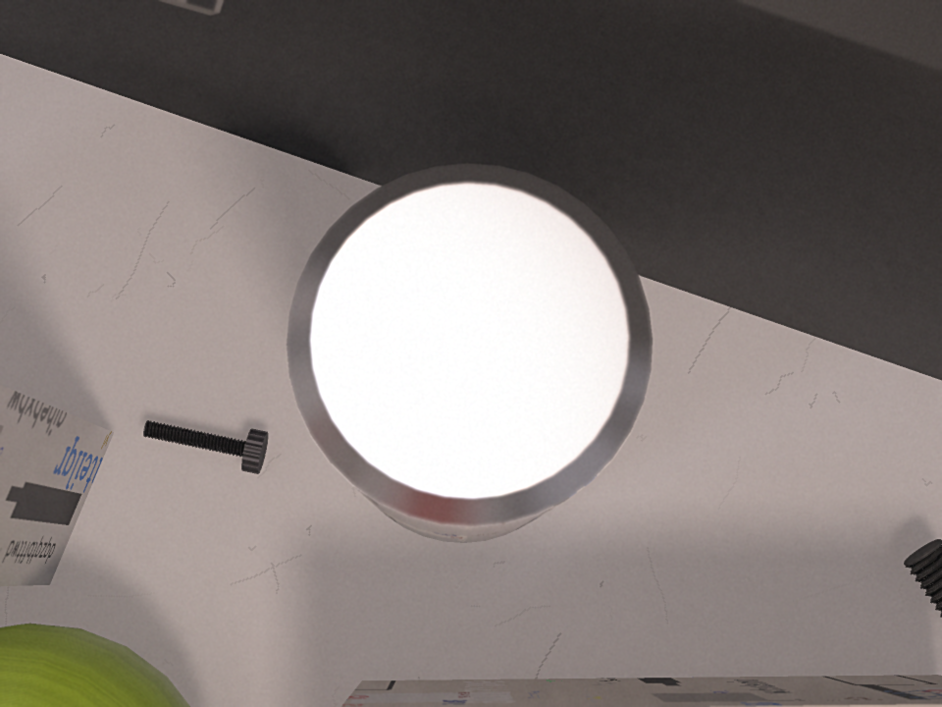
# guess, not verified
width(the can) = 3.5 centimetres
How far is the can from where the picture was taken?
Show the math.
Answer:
Actual size ≈ 5.2 cm
Edges: (341, 216), (598, 473)
Apparent size = √((598 - 341)² + (473 - 216)²) = 363 px
Focal length ≈ 1610 px
Depth = focal length · actual size / apparent size = 1610 · 5.2 / 363 = 23.1 cm
